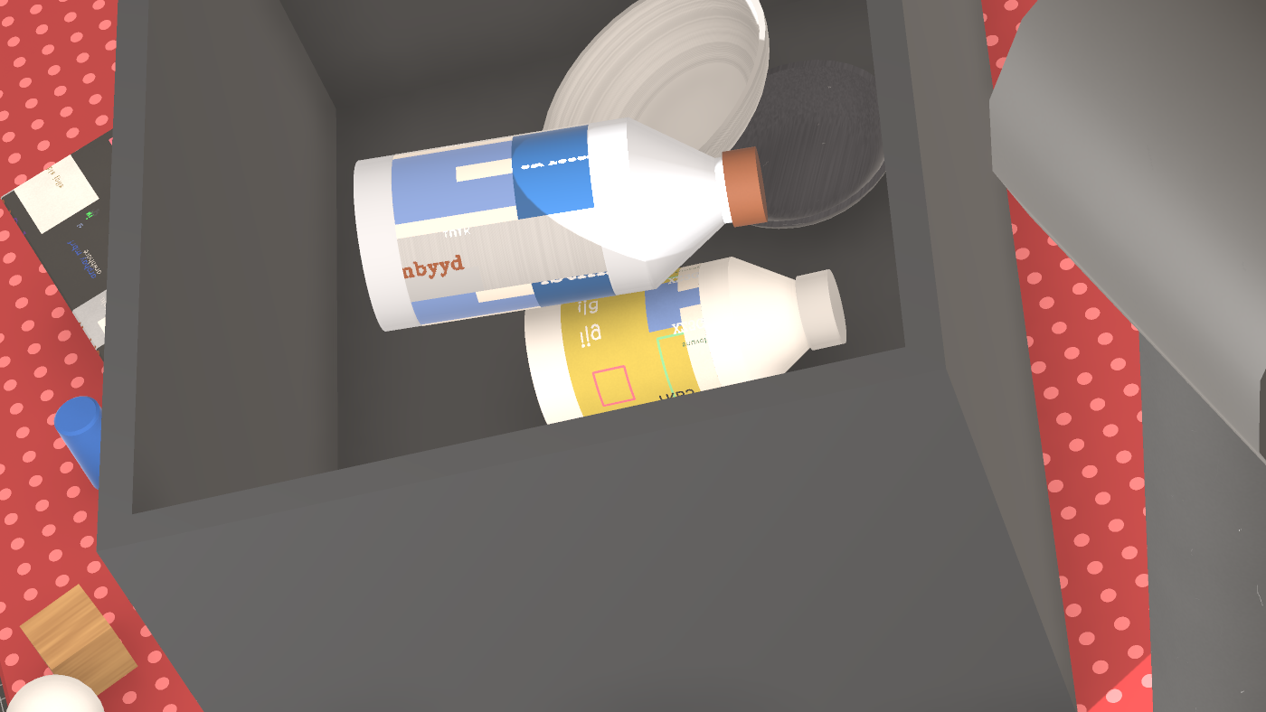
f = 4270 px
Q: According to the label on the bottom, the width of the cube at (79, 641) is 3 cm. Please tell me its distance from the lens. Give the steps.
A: Actual size: about 3.0 cm, as given
Edge pixels: (48, 667), (109, 624)
Apparent size = sqrt((109 - 48)^2 + (667 - 624)^2) = 75 px
Depth = focal length * actual size / apparent size = 4270 * 3.0 / 75 = 170.8 cm
